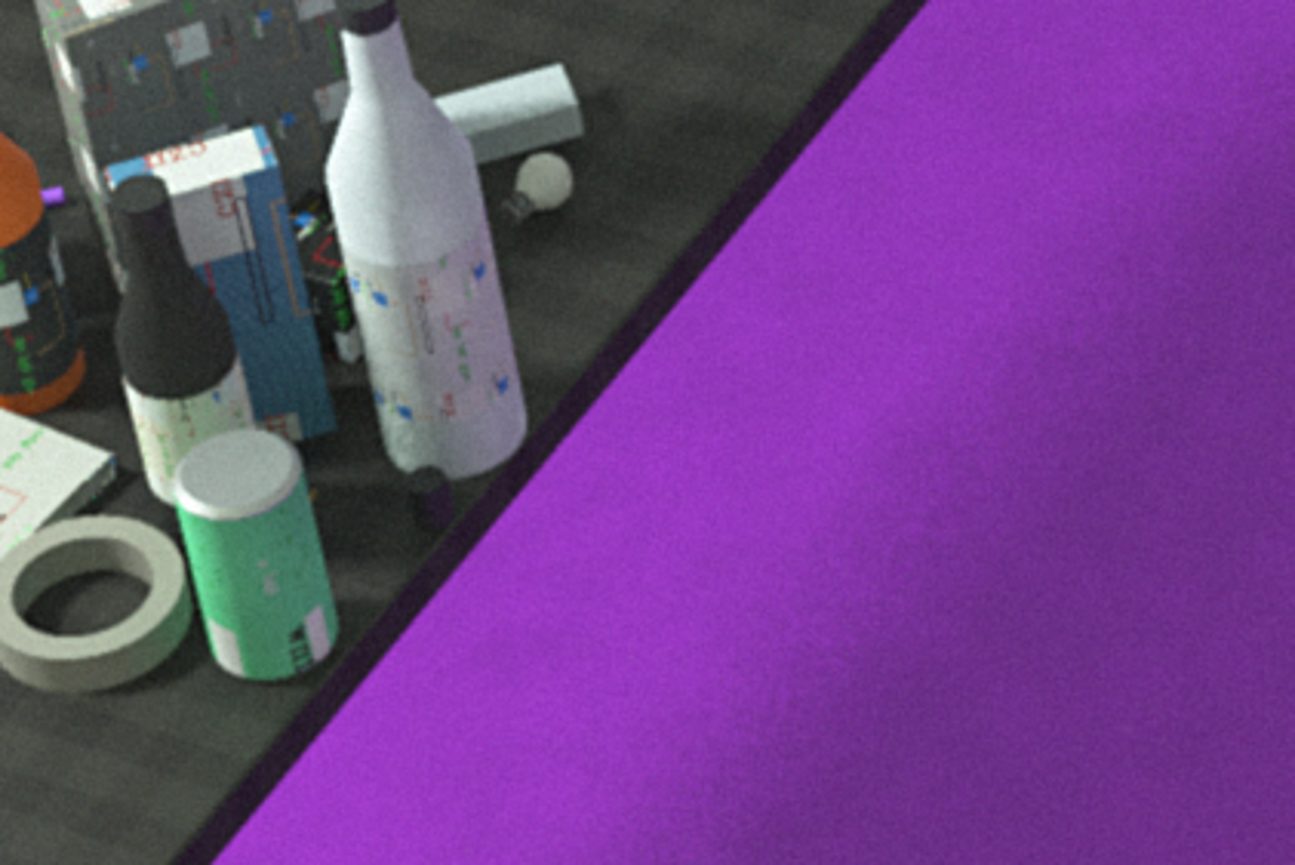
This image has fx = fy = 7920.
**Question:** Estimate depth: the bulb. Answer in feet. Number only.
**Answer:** 14.1

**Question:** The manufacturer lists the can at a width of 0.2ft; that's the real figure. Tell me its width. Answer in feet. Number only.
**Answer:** 0.2

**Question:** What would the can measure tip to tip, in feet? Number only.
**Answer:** 0.4

